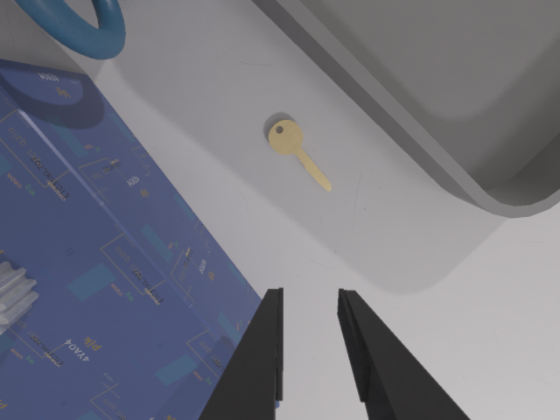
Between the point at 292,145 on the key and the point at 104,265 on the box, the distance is 10.8 centimeters.
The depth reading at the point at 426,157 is 16.2 centimeters.
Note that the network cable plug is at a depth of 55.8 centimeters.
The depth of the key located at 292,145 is 17.9 centimeters.
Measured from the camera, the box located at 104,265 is 12.1 centimeters away.
